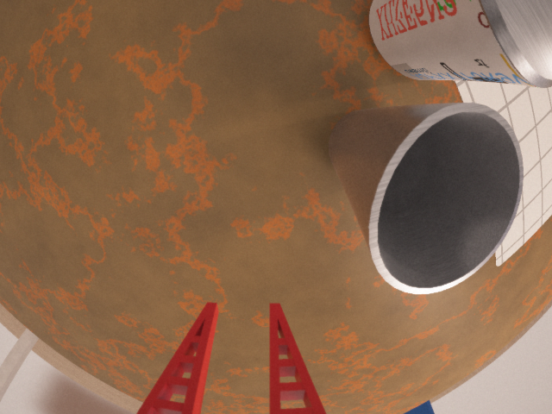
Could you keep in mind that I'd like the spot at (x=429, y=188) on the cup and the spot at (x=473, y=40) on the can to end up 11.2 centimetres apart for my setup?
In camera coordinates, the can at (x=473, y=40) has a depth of 6.3 centimetres.
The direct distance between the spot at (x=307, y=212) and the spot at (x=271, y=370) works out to 14.5 centimetres.
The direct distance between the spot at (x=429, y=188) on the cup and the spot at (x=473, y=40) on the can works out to 9 centimetres.
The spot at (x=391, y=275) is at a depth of 8.6 centimetres.
